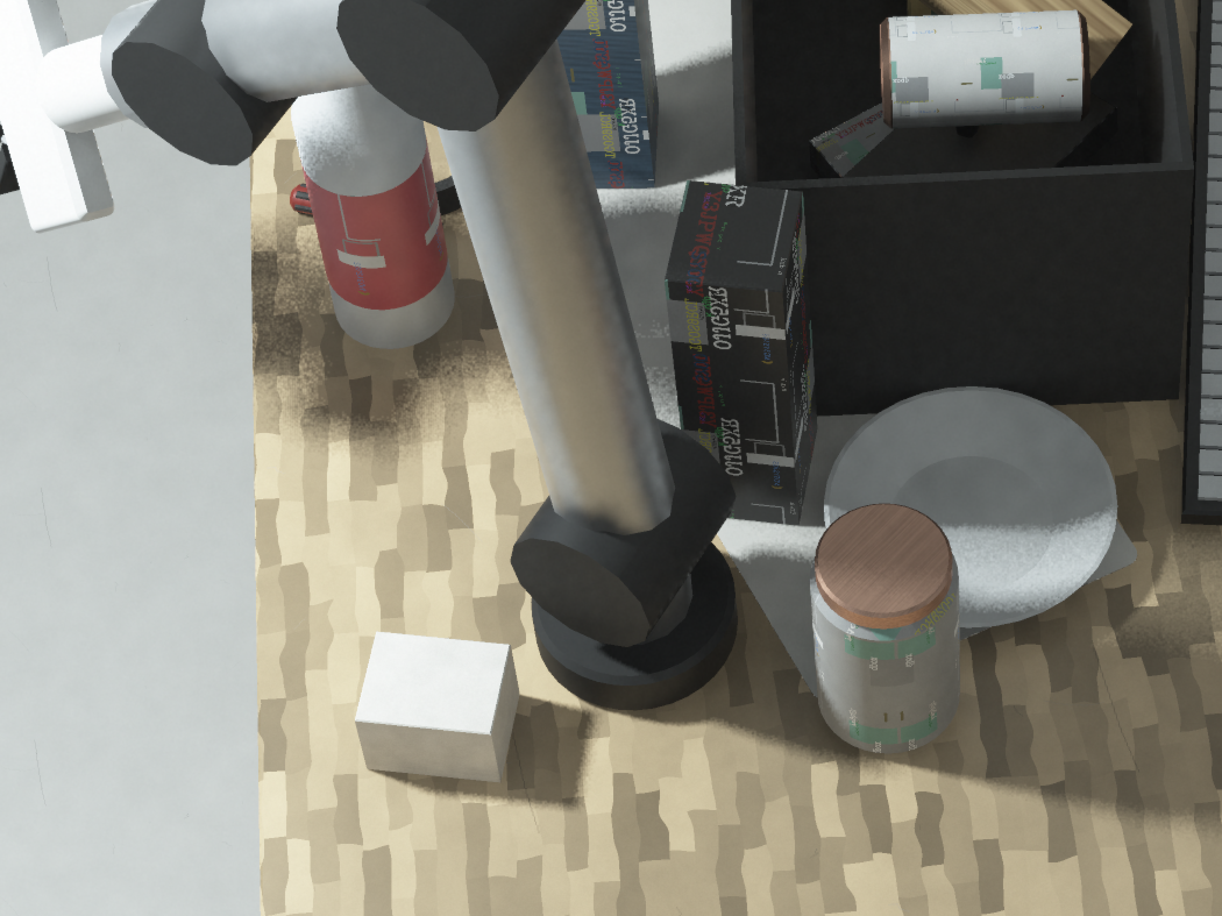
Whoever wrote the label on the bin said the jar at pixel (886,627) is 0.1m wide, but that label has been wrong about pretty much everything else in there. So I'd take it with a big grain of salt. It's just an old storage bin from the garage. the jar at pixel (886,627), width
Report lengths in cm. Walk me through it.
Depth ≈ 214.7 cm
Endpoints: (813, 629), (957, 626)
Size in pixels = √((957 − 813)² + (629 − 626)²) = 144 px
Focal length ≈ 3860 px
Actual size = depth × size in pixels / focal length = 214.7 × 144 / 3860 = 8.0 cm
